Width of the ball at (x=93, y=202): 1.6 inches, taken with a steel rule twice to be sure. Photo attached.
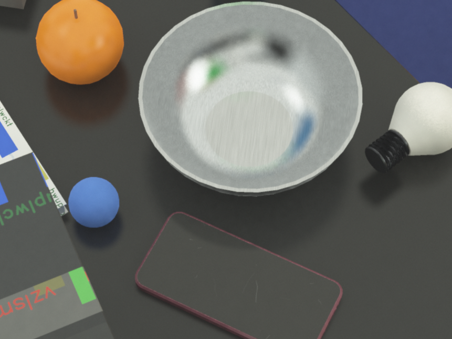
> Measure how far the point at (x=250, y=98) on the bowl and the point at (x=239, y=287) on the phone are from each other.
7.1 inches
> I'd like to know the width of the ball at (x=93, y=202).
1.6 inches
